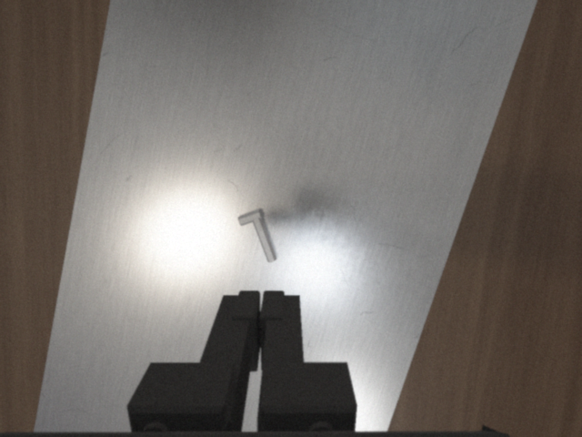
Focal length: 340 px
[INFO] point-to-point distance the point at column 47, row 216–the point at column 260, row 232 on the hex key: 15 cm.
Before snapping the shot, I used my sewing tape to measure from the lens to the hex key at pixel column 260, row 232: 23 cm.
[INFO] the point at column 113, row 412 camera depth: 25.8 cm.
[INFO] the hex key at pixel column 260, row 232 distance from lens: 23 cm.
